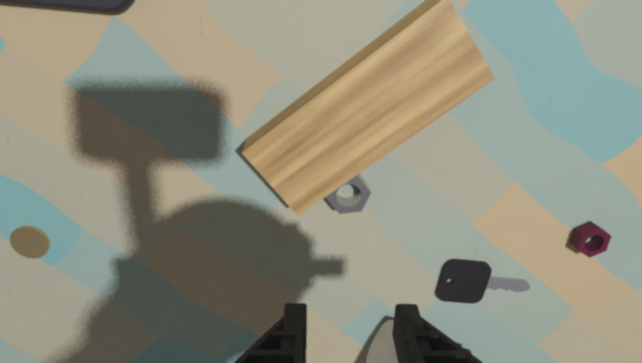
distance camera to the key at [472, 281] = 9.8 inches
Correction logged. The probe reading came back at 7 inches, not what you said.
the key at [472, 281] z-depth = 7 inches
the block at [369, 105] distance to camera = 5.2 inches
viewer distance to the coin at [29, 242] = 6.4 inches
